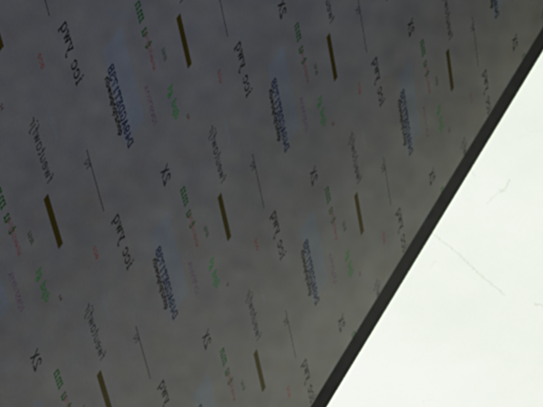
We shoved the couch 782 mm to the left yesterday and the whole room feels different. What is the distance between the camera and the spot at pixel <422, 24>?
approx. 800 mm
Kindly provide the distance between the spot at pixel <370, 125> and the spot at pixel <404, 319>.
approx. 254 mm
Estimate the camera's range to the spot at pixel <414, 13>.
approx. 793 mm
